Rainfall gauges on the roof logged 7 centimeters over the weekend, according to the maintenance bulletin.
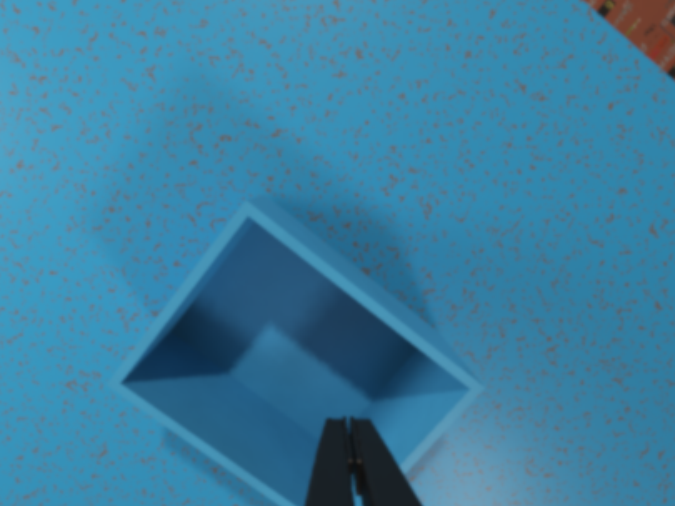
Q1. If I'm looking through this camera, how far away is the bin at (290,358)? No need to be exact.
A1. 31 centimeters

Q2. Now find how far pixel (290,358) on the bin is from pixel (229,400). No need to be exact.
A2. 5 centimeters

